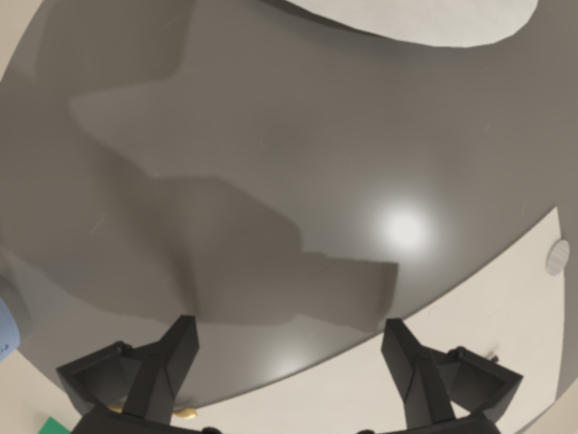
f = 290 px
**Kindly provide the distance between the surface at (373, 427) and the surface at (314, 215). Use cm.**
14.9 cm.

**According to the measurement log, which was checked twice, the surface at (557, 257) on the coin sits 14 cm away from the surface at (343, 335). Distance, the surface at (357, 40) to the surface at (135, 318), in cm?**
16.6 cm.

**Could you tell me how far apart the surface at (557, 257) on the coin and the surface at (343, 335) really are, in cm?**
14 cm.

